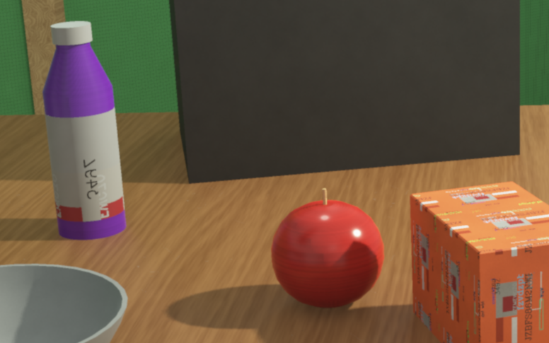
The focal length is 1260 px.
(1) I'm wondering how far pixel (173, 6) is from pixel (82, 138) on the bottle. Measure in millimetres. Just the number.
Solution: 191
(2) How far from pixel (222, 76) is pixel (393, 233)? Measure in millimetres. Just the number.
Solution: 231
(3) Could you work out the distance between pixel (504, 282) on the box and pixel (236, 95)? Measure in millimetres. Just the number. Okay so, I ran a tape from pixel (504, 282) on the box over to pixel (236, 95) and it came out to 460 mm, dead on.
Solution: 460
